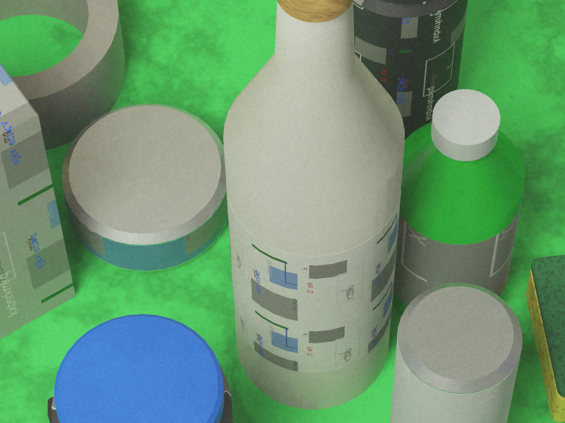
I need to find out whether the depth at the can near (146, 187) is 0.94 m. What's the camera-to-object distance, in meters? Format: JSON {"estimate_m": 0.989}
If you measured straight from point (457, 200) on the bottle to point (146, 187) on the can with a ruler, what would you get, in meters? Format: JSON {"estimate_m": 0.179}
